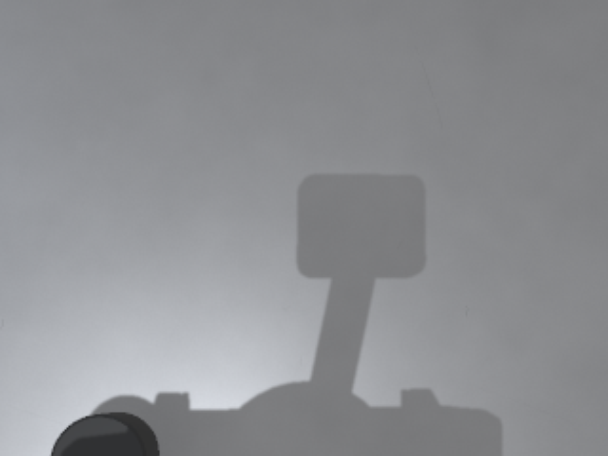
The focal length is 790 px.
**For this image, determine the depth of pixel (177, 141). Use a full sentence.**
In camera coordinates, pixel (177, 141) has a depth of 31.8 centimeters.

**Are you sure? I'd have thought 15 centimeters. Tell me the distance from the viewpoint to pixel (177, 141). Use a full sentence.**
The distance between the lens and pixel (177, 141) is 31.8 centimeters.

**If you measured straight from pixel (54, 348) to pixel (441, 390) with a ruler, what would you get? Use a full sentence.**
The vector from pixel (54, 348) to pixel (441, 390) has a length of 15 centimeters.

